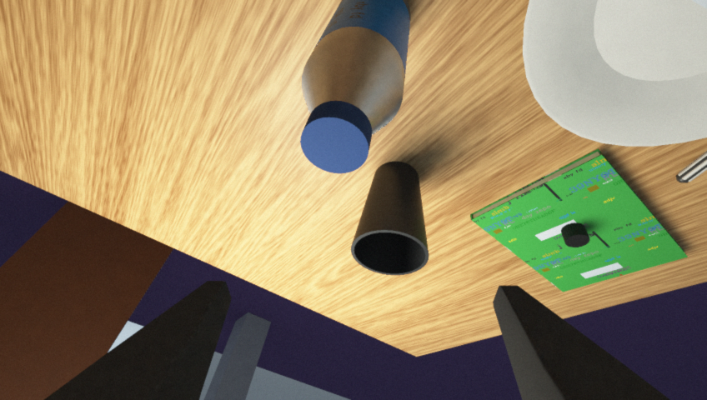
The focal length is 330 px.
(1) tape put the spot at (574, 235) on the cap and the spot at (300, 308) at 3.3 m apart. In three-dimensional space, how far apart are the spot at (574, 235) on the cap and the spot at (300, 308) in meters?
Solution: 3.3 m
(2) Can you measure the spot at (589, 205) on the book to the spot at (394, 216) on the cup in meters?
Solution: about 0.272 m
